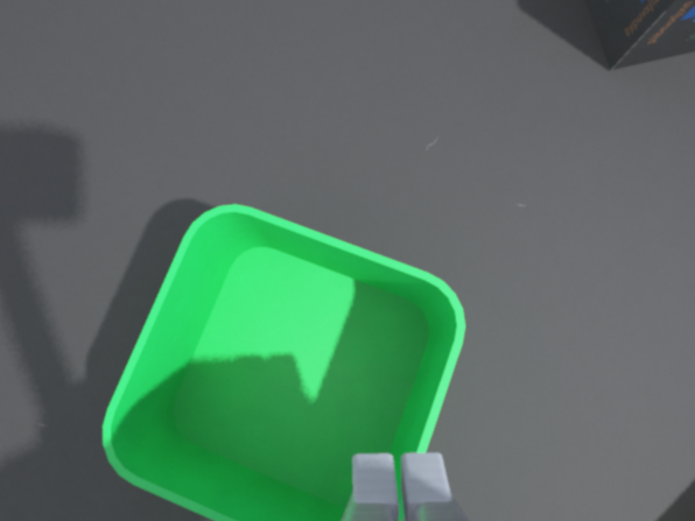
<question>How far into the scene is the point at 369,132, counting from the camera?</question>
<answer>9.2 inches</answer>
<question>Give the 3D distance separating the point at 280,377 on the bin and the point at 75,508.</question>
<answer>3.7 inches</answer>
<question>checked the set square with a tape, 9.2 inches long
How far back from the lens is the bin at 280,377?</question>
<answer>8.4 inches</answer>
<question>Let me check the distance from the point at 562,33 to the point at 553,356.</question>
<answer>5.6 inches</answer>
